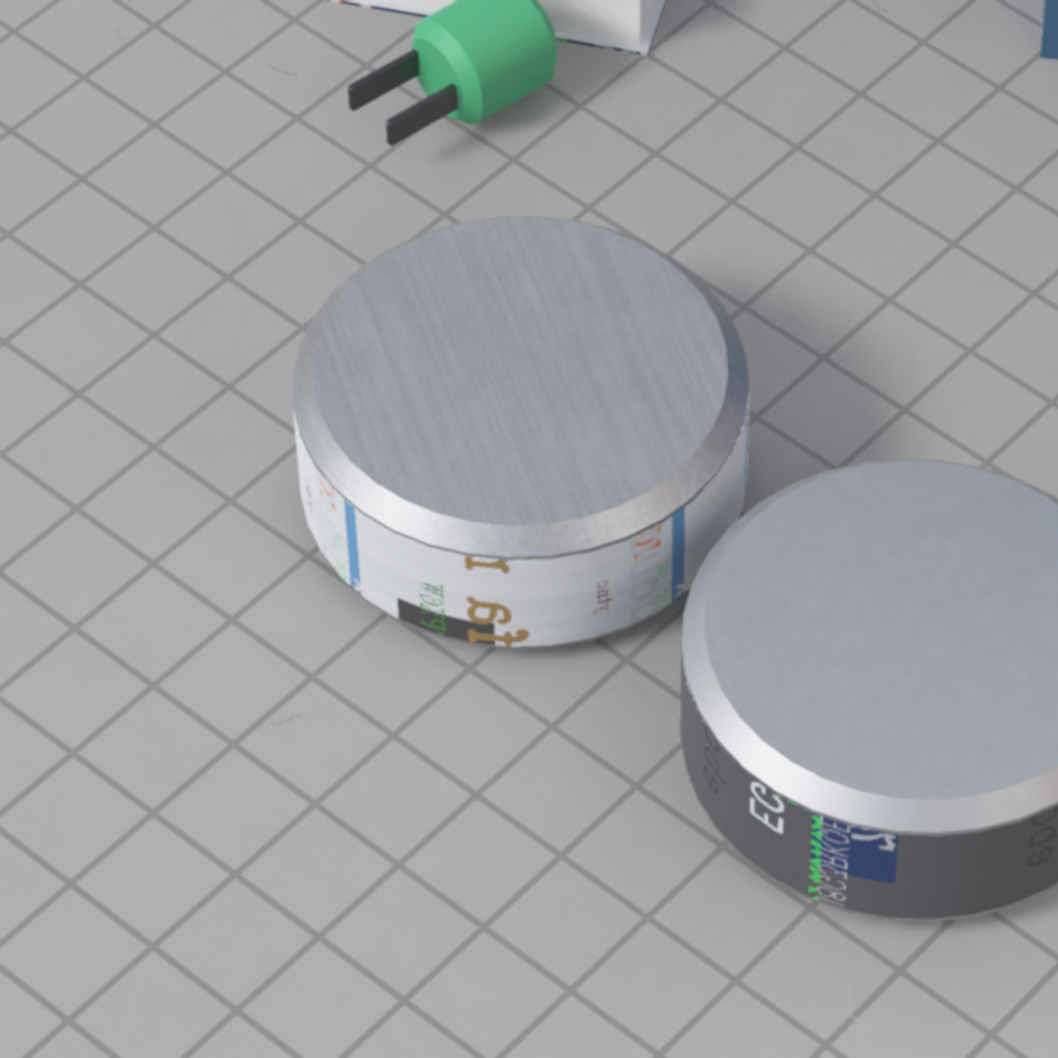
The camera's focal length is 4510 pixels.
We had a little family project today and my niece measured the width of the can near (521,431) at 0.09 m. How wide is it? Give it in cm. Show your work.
Real size = 9.0 cm (given)
Answer: 9.0 cm
